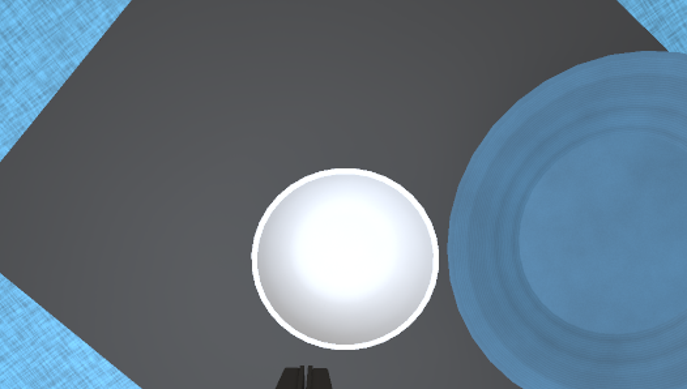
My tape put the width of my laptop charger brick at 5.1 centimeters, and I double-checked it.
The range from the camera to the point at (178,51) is 33.3 centimeters.
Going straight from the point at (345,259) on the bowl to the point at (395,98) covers 9.4 centimeters.
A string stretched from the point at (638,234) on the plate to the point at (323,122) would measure 18.7 centimeters.
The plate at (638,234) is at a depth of 34.9 centimeters.
